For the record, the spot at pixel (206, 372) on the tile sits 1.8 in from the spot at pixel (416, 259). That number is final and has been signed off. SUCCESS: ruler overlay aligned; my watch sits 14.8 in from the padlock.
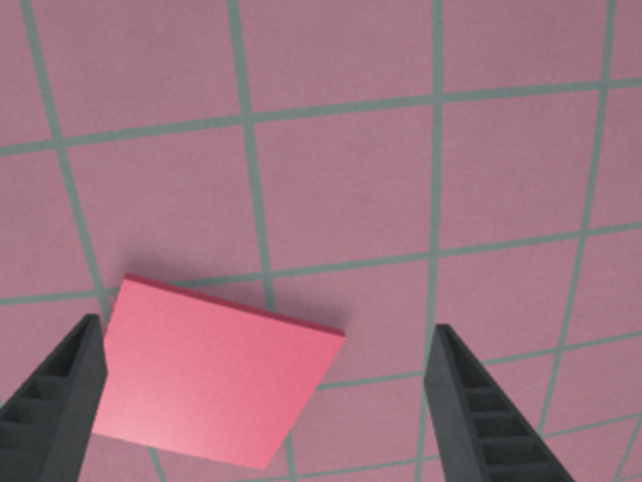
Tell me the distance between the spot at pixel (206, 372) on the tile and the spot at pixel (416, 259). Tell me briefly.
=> It's 1.8 in.
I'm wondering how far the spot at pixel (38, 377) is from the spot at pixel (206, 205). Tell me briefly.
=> I get 1.6 in.
